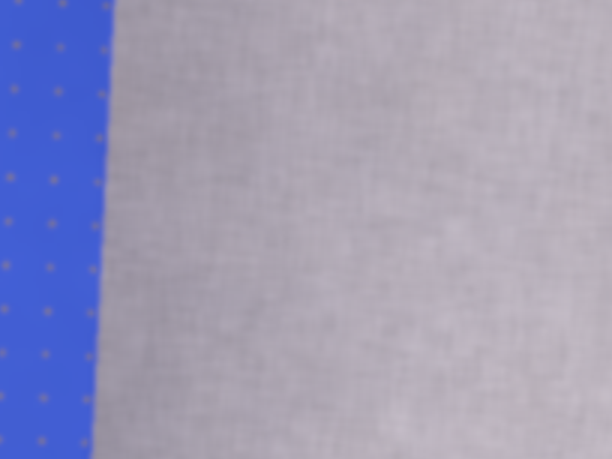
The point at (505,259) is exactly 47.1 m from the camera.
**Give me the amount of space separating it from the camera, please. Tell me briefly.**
47.1 m can't be right. It looks like about 47.1in.

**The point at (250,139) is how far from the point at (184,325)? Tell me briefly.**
I'd say 5.7in.

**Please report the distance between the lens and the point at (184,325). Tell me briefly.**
Roughly 44.9in from the viewpoint.

